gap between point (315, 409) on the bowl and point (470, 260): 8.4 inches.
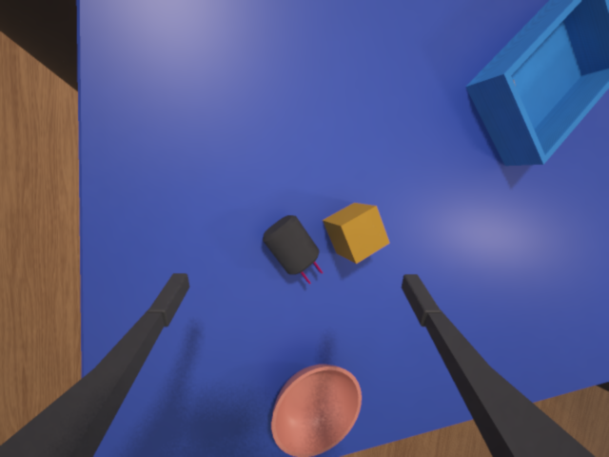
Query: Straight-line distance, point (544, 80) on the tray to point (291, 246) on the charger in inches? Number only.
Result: 12.5
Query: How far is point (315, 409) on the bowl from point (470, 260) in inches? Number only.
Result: 8.4
